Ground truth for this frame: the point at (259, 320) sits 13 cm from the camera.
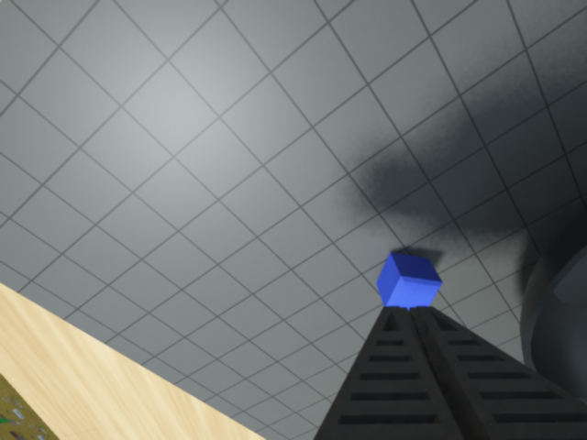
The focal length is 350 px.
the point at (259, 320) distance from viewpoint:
13 cm
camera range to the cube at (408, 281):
10.4 cm
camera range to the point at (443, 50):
8.4 cm
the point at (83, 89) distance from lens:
8.5 cm
